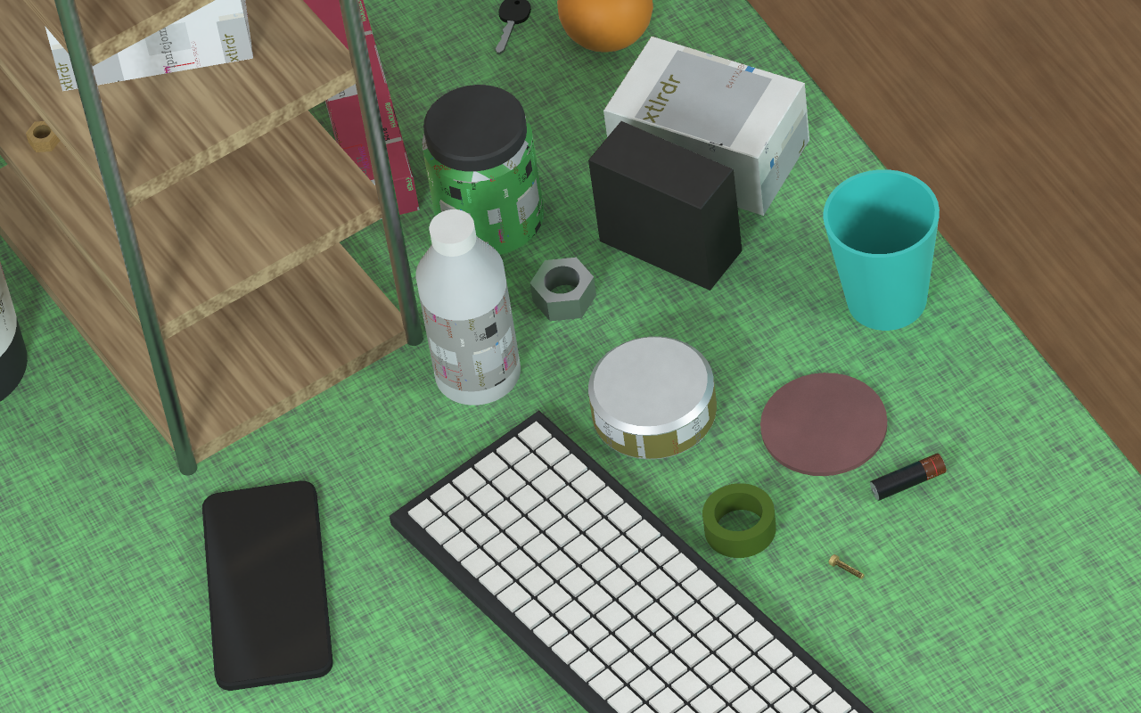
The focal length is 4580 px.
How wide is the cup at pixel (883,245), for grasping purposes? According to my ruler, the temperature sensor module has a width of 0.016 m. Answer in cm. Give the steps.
Distance ≈ 307.9 cm
Edges: (829, 242), (933, 256)
Size in pixels = √((933 - 829)² + (256 - 242)²) = 105 px
True size = distance · size in pixels / focal length = 307.9 · 105 / 4580 = 7.1 cm
